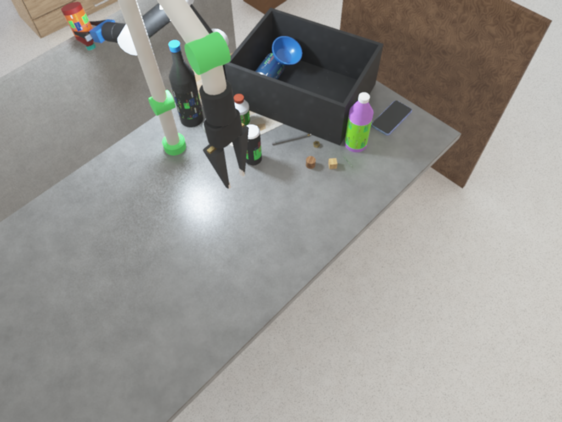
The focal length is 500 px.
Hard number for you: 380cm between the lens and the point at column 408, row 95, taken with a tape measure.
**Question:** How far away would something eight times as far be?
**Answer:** 3040cm

